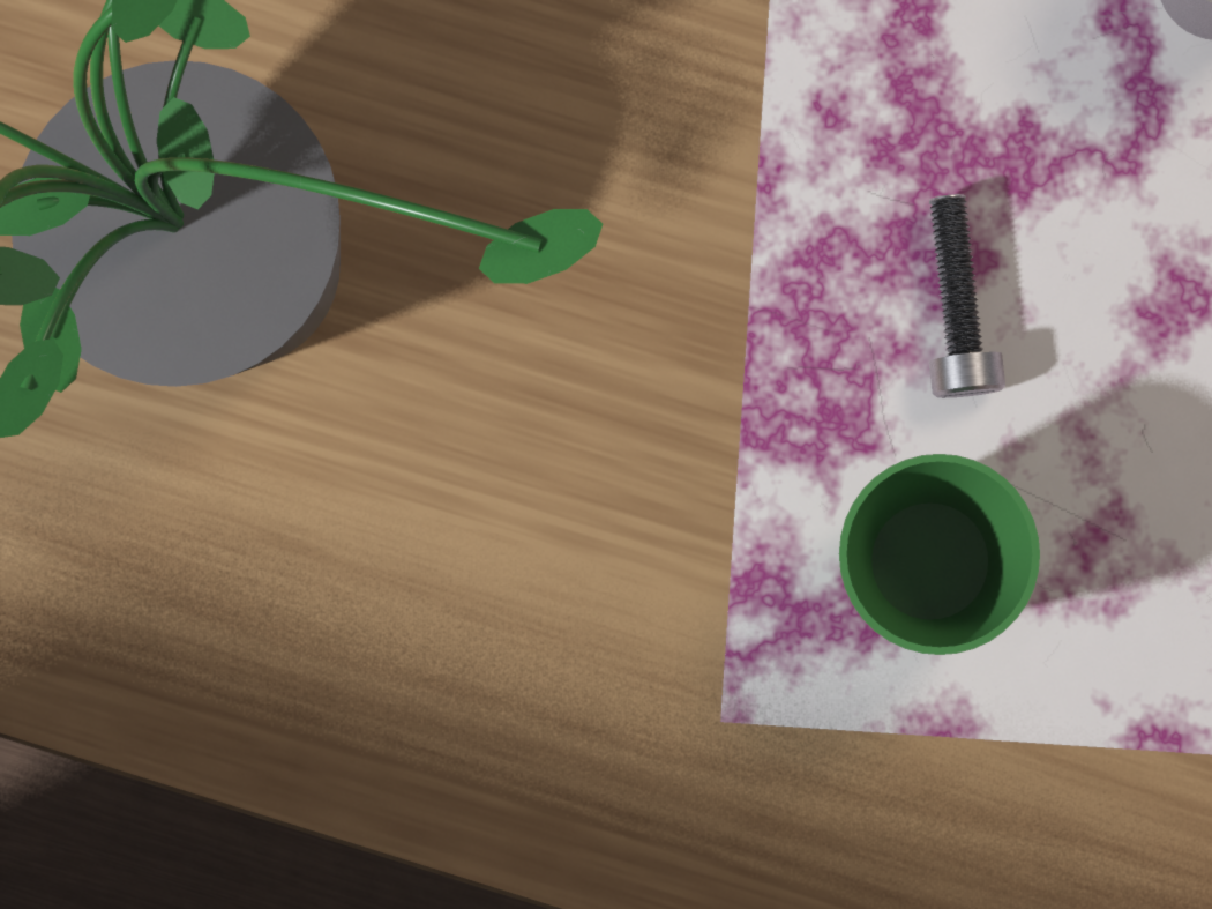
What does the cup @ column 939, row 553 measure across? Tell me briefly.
My estimate is 3 in.

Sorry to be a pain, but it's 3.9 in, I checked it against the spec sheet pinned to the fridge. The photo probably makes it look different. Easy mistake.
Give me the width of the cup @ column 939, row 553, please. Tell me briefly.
3.9 in

